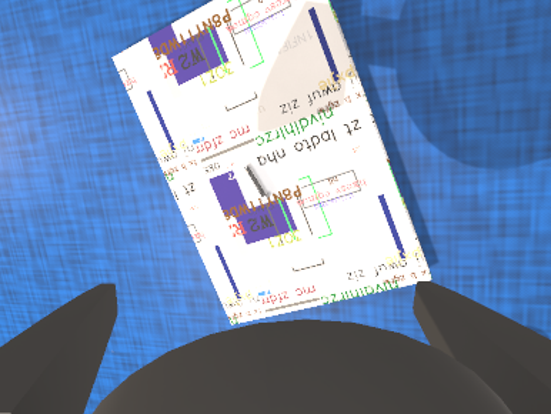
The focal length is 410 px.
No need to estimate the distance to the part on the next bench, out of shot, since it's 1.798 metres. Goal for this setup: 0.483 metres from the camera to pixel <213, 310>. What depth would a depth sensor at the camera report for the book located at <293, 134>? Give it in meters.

0.219 metres

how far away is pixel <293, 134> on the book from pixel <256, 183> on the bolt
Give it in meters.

0.034 metres

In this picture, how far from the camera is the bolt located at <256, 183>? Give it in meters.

0.229 metres

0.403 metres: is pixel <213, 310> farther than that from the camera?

Nope

